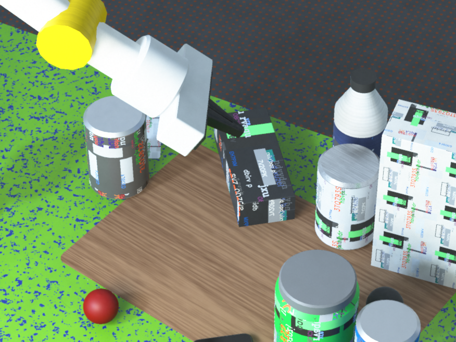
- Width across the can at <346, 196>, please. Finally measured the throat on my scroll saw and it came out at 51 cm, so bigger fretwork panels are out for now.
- The width across the can at <346, 196> works out to 7 cm.
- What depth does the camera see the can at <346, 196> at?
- The depth of the can at <346, 196> is 167 cm.
